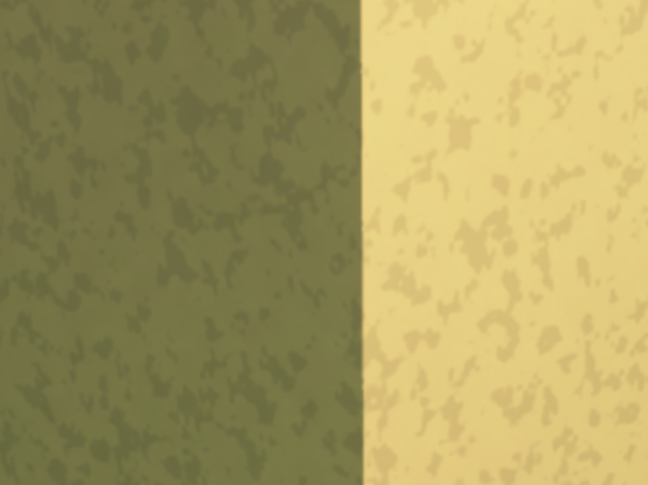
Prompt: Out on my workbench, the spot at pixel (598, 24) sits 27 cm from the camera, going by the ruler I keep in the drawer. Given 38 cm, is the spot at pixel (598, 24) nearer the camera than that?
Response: Yes

